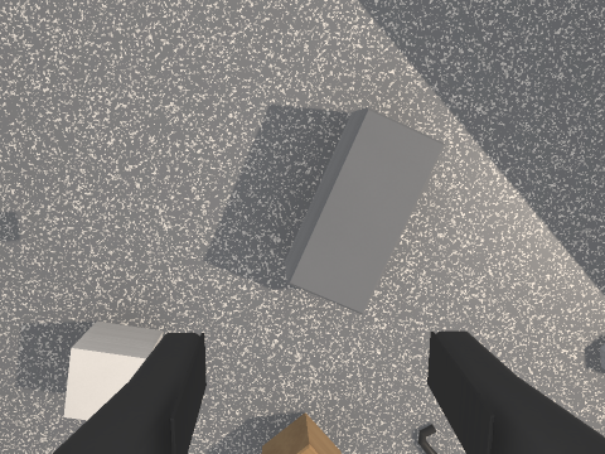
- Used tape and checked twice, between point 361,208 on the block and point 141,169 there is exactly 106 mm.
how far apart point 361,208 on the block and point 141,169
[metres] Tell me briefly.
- The answer is 0.106m.
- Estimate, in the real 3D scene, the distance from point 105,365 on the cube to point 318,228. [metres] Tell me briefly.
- I get 0.11m.
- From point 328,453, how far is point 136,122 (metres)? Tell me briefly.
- 0.183m
